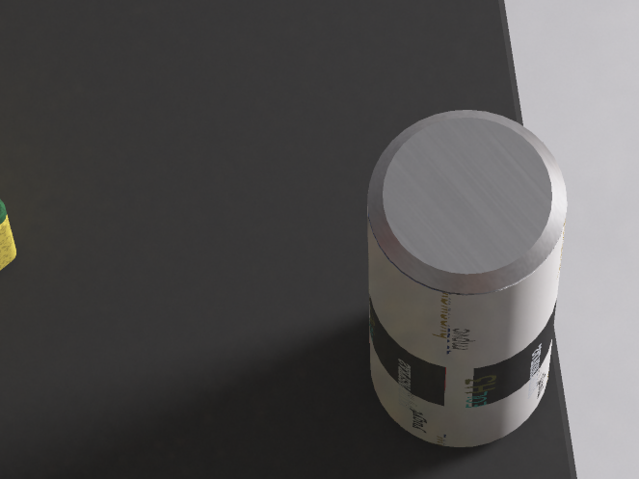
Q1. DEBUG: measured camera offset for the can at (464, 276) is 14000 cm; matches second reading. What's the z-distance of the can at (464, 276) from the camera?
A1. It looks closer to 97 cm, so I'd double-check that 14000 cm.

